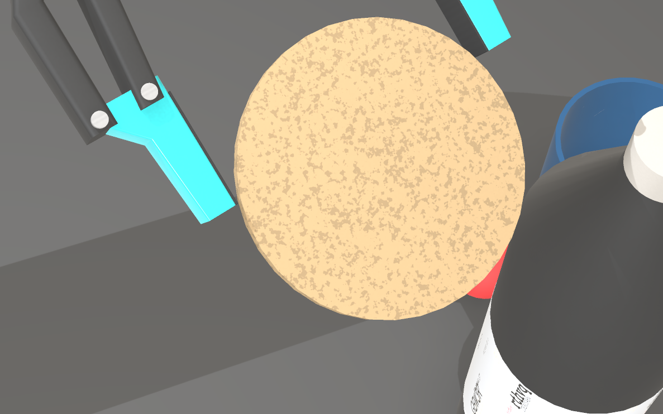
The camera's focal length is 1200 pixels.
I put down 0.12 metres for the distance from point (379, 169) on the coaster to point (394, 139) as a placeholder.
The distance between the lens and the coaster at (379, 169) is 0.34 metres.
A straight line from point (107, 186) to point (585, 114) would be 0.295 metres long.
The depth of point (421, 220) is 0.342 metres.
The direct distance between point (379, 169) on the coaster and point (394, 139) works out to 0.01 metres.
